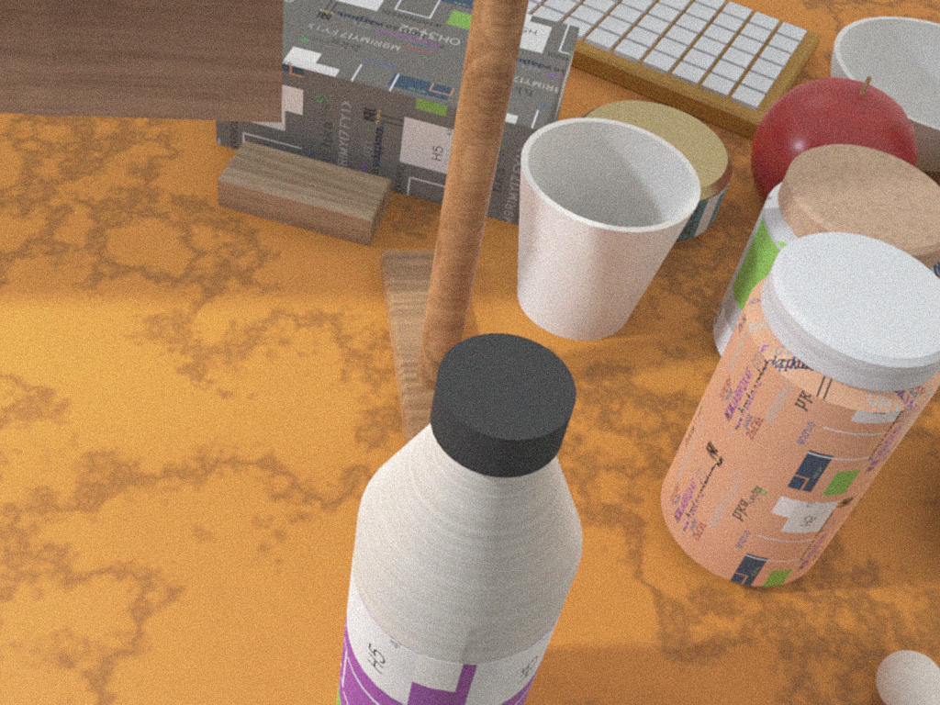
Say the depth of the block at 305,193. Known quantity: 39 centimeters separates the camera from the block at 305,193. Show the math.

Depth = 39.0 cm (your figure)
Answer: 39.0 cm
